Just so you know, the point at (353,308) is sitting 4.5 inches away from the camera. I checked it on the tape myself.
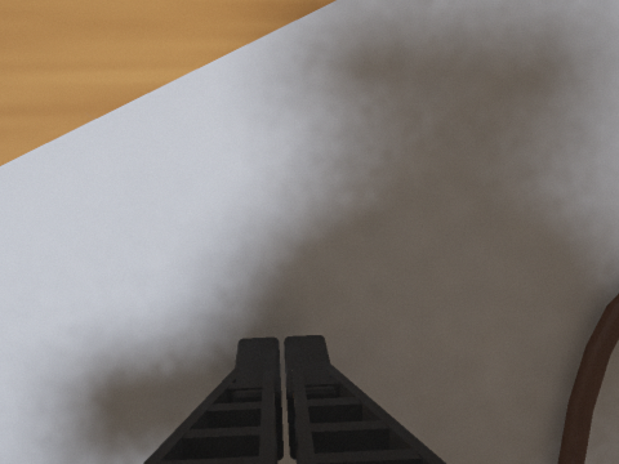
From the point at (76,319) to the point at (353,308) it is 2.2 inches.
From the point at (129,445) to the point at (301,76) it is 3.2 inches.
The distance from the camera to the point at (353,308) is 4.5 inches.
